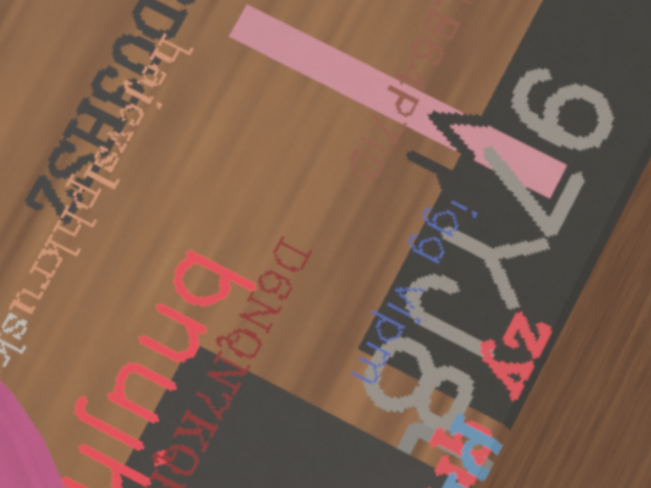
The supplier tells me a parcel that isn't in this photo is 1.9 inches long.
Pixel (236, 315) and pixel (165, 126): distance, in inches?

The Euclidean distance from pixel (236, 315) to pixel (165, 126) measures 1.7 inches.

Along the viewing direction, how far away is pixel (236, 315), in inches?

Measured from the camera, pixel (236, 315) is 27.5 inches away.

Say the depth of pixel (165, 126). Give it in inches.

Pixel (165, 126) has a depth from the camera of 27.9 inches.

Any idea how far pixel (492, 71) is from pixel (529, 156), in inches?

The vector from pixel (492, 71) to pixel (529, 156) has a length of 0.8 inches.

